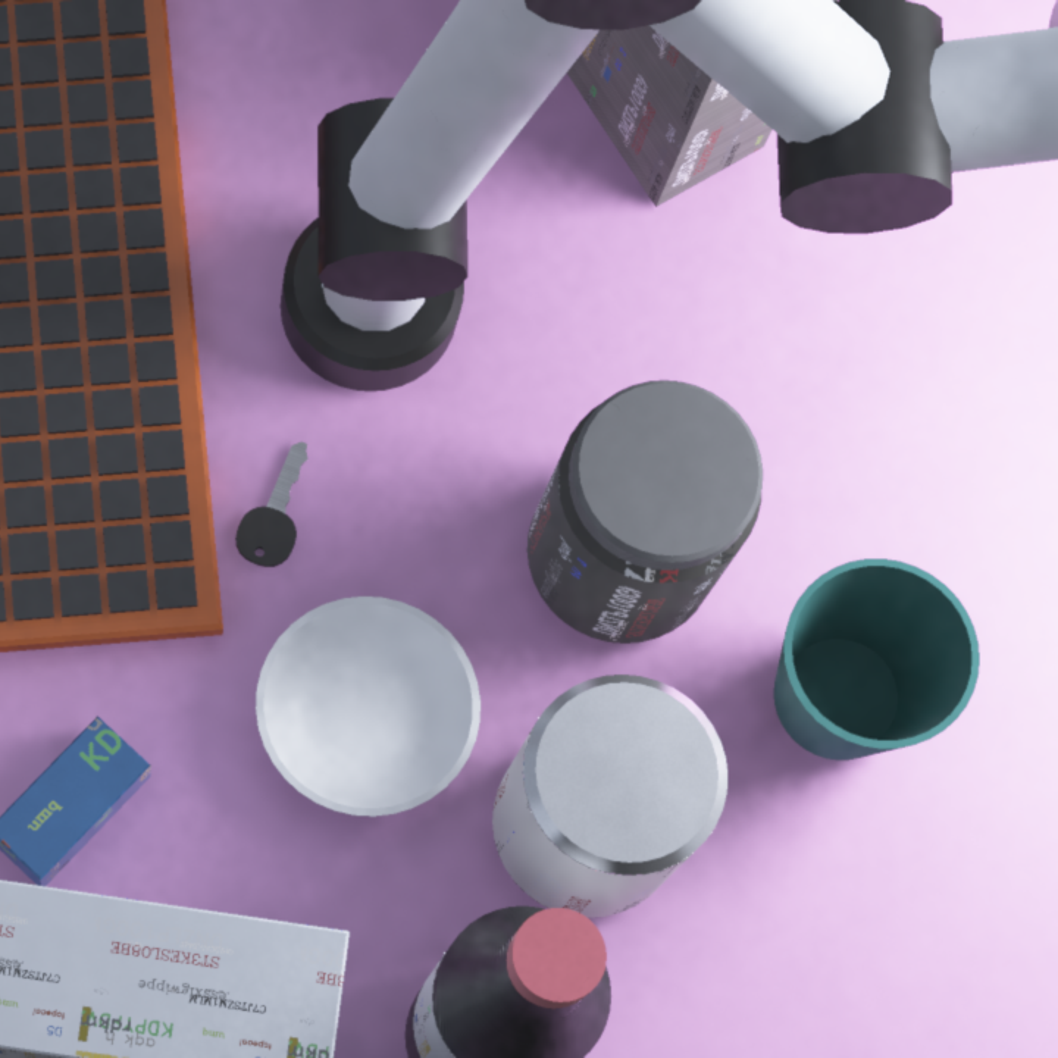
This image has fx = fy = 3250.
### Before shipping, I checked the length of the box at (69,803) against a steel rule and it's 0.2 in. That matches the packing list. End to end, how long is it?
0.2 in can't be right. It looks like about 0.2 feet.

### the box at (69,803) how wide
Something like 0.1 feet.

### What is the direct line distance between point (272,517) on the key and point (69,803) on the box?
It comes to 0.5 feet.

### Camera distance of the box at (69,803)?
Roughly 4.1 feet from the viewpoint.

